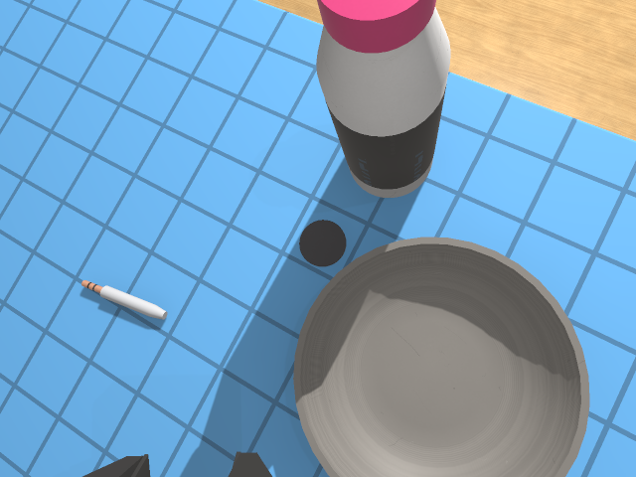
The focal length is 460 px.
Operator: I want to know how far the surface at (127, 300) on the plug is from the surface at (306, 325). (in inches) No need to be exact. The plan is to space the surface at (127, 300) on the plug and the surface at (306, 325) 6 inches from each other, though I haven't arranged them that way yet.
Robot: about 4 inches
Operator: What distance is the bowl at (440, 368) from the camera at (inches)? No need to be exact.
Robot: about 8 inches
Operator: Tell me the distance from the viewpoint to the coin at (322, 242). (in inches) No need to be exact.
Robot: about 9 inches
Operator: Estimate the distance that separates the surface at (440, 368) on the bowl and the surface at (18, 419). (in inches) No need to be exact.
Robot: about 9 inches
